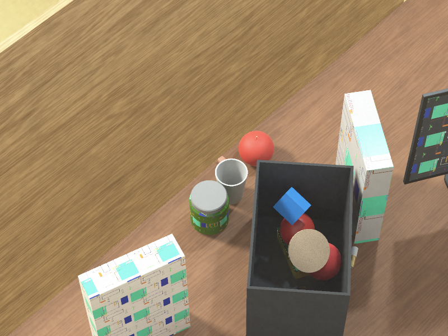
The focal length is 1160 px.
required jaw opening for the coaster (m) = 0.09
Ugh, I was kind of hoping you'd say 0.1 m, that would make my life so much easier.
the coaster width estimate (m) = 0.09
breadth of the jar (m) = 0.08
